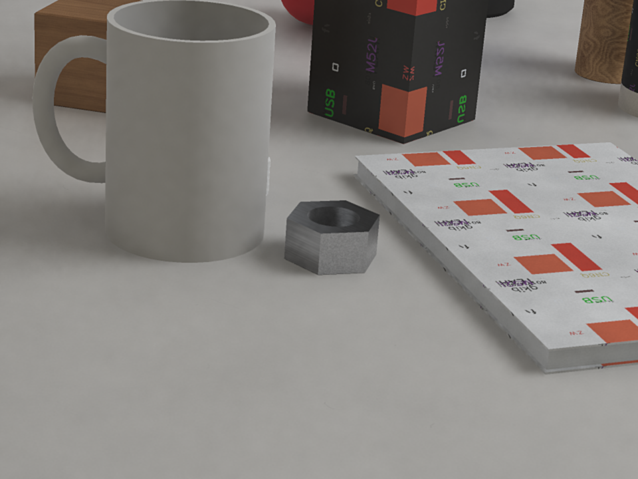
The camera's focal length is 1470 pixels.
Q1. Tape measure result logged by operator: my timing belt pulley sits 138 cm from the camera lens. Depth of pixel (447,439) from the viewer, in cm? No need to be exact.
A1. 54 cm.

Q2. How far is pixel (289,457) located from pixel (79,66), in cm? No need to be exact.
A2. 39 cm.

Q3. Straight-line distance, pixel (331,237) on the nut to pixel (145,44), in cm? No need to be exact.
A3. 12 cm.

